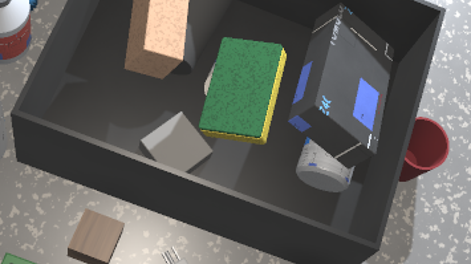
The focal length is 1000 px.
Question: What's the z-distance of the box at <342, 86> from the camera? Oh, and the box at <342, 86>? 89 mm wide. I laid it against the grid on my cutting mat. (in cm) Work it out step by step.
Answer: Physical span ≈ 8.9 cm (from the question)
Edge pixels: (302, 74), (385, 97)
Span in the image = sqrt((385 - 302)^2 + (97 - 74)^2) = 86 px
Distance from the camera = focal length * physical span / span in the image = 1000 * 8.9 / 86 = 103.5 cm
